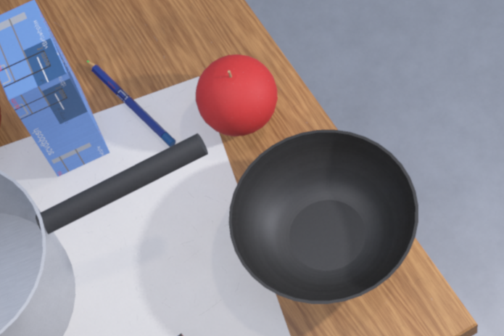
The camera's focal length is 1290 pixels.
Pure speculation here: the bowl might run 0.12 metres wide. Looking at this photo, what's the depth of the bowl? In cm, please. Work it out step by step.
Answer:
Physical size ≈ 18.1 cm
Edges: (229, 216), (418, 216)
Size in the image = 418 - 229 = 189 px
Distance from the camera = focal length × physical size / size in the image = 1290 × 18.1 / 189 = 123.5 cm
